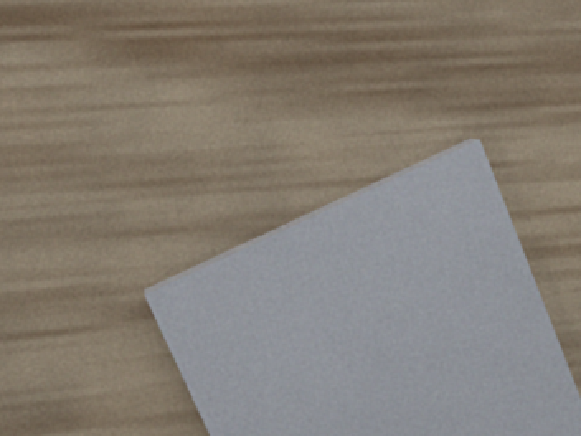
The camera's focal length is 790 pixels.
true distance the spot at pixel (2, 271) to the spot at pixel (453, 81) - 12.9 centimetres
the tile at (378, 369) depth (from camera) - 21.4 centimetres
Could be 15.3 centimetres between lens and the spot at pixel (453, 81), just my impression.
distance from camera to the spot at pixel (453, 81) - 21.6 centimetres
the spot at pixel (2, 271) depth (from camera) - 19.9 centimetres
